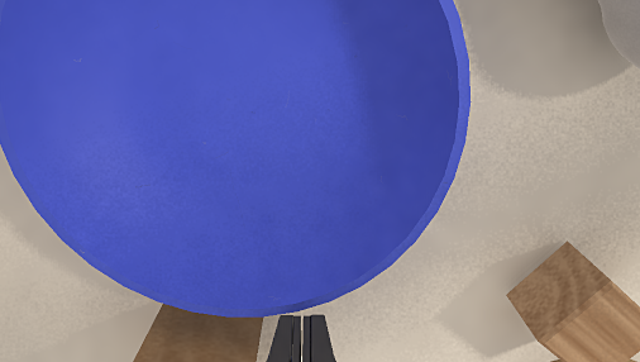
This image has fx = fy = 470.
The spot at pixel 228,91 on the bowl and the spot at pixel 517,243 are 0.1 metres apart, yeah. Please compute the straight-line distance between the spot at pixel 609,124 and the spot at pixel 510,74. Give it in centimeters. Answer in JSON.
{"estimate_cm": 3.4}
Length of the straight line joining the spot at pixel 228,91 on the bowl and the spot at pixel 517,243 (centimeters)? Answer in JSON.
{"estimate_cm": 10}
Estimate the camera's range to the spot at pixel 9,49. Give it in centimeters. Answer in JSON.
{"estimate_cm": 10.6}
